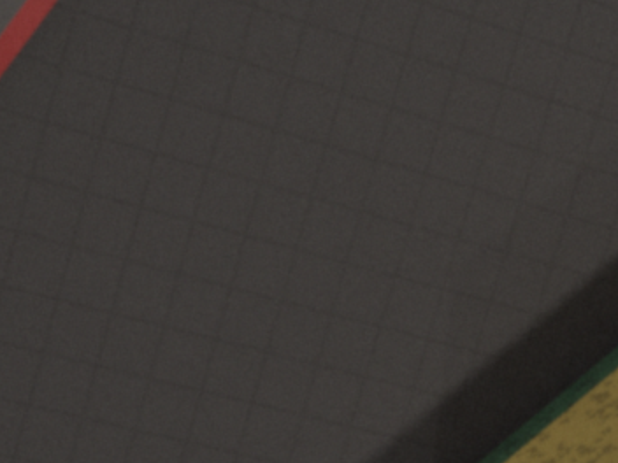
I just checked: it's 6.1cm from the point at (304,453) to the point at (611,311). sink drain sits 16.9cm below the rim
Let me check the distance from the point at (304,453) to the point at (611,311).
6.1cm.

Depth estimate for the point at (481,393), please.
21.9cm.

